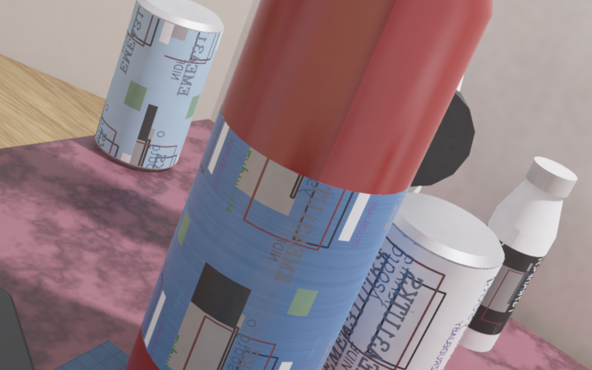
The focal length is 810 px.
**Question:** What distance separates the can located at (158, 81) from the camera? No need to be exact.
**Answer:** 57 centimetres

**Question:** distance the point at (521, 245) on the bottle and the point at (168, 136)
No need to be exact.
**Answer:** 26 centimetres

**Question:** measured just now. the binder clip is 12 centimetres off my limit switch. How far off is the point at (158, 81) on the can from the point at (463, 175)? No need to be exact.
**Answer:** 25 centimetres

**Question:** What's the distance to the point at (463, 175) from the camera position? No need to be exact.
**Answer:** 65 centimetres

